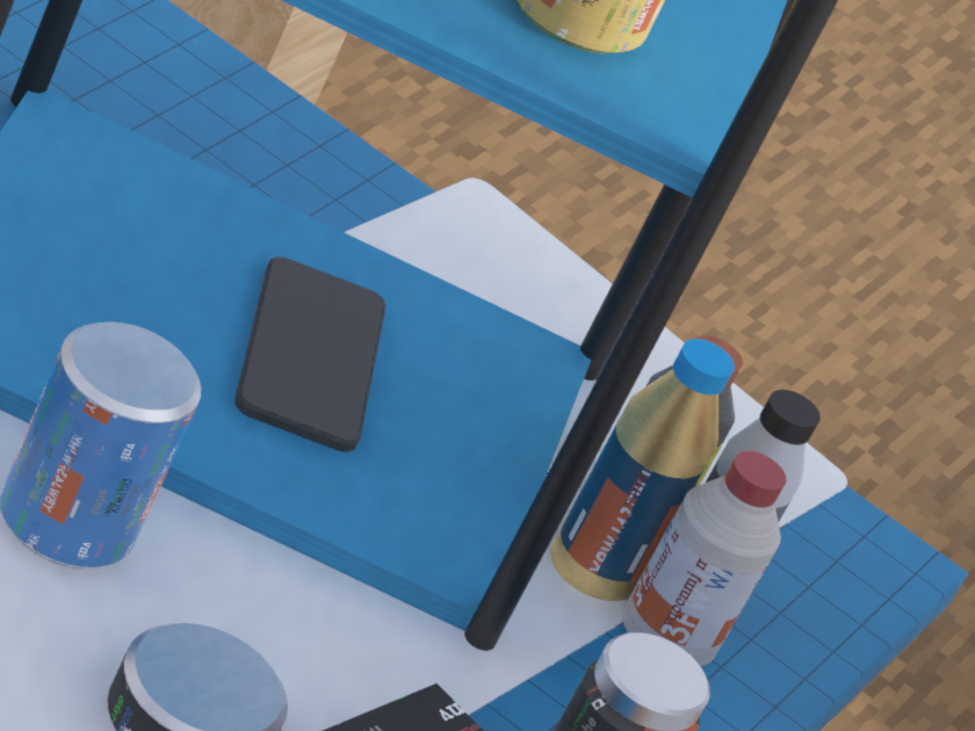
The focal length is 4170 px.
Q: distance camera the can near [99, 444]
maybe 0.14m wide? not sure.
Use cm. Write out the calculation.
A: Real size ≈ 7.3 cm
Edges: (31, 416), (164, 473)
Size in pixels = sqrt((164 - 31)^2 + (473 - 416)^2) = 145 px
Depth = focal length * real size / size in pixels = 4170 * 7.3 / 145 = 209.9 cm
